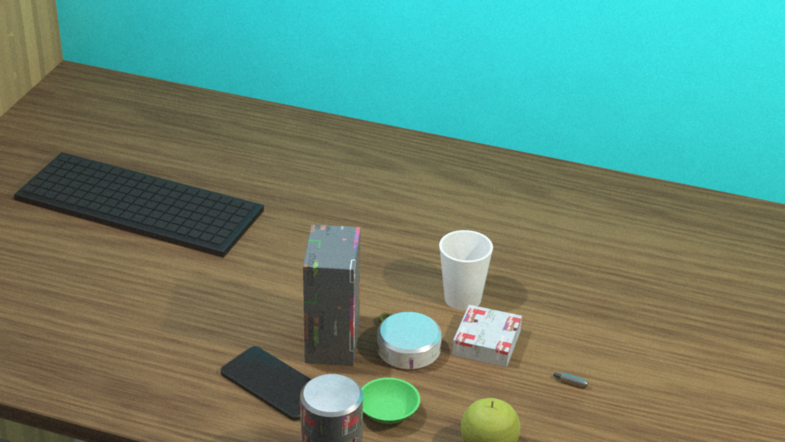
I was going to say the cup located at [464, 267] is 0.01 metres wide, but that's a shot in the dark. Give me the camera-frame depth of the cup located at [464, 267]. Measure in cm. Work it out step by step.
Physical span ≈ 6.1 cm
Opposite edges: (442, 270), (487, 270)
Span in pixels = 487 − 442 = 45 px
Focal length ≈ 1450 px
Depth = focal length × physical span / span in pixels = 1450 × 6.1 / 45 = 196.6 cm
